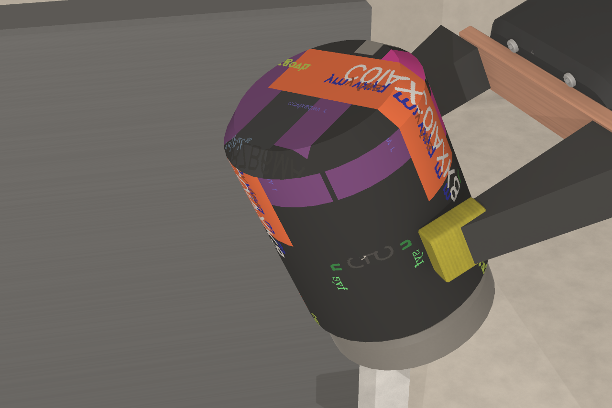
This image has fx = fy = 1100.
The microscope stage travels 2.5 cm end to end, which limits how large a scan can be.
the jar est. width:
6.5 cm
